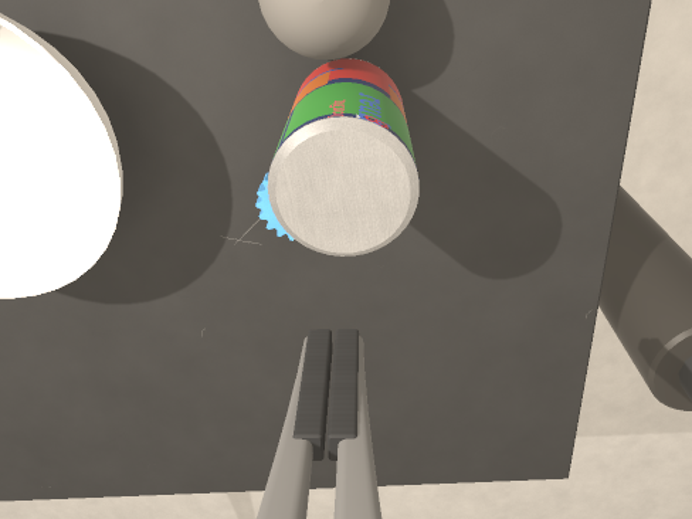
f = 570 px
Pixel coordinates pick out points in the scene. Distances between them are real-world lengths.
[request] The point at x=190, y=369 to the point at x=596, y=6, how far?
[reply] 37.9cm
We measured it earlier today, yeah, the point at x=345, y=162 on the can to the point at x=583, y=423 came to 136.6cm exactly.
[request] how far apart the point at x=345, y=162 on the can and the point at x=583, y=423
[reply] 136.6cm
